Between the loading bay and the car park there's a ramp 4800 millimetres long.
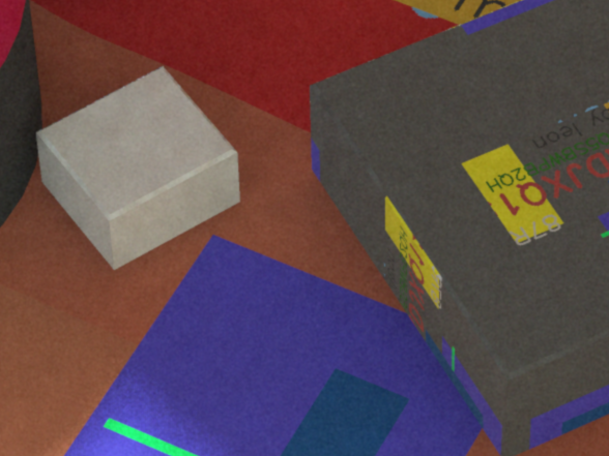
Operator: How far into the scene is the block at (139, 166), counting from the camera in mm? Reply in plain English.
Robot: The block at (139, 166) sits about 664 millimetres away.
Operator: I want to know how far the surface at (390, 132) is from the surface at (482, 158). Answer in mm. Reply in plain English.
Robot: Roughly 18 millimetres.
